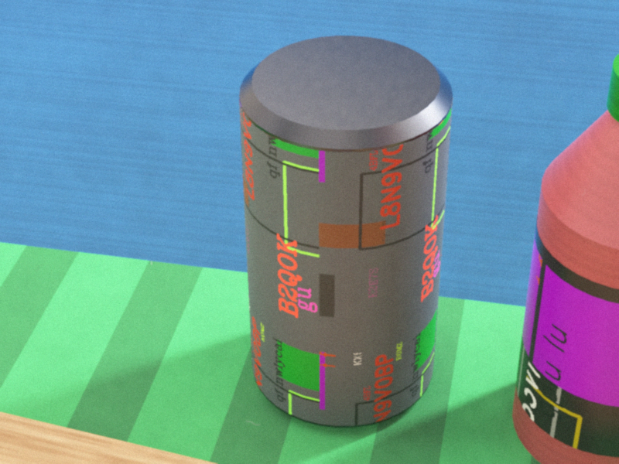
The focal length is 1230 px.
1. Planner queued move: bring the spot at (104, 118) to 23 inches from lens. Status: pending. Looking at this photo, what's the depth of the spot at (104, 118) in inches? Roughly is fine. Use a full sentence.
The spot at (104, 118) is at a depth of 31 inches.
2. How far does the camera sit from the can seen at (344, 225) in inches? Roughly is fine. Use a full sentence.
Seen from the camera, the can seen at (344, 225) lies at a depth of 15 inches.
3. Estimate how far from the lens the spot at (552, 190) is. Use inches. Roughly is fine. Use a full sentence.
The spot at (552, 190) has a depth from the camera of 15 inches.
